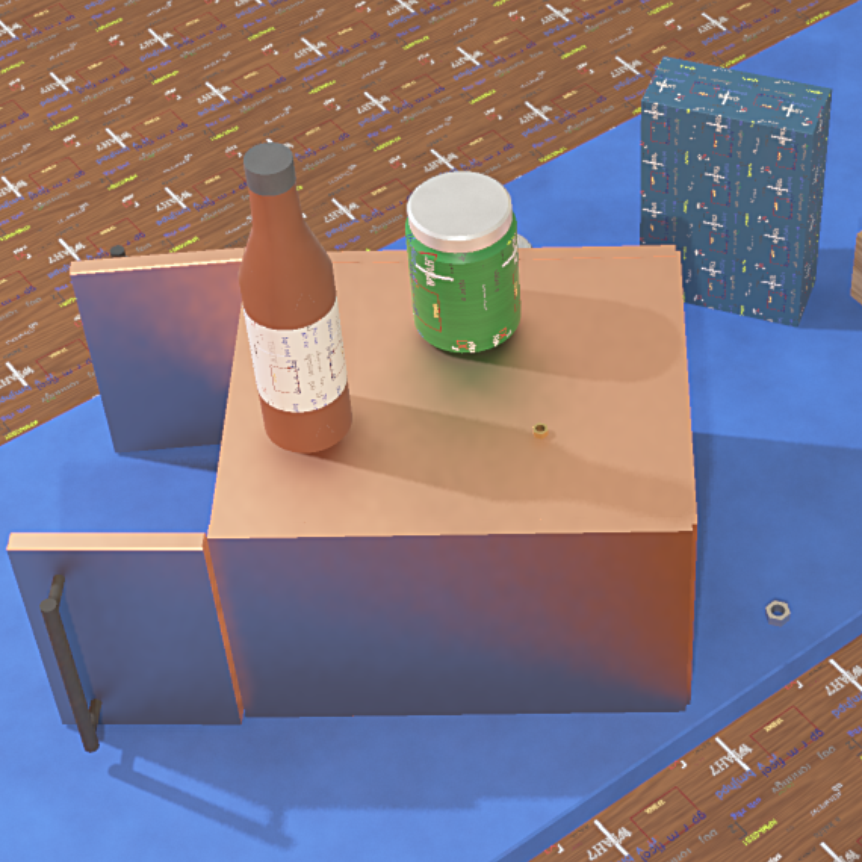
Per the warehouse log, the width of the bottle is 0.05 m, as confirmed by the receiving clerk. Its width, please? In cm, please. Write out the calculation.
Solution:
Actual span: about 5.0 cm, as given
Answer: 5.0 cm
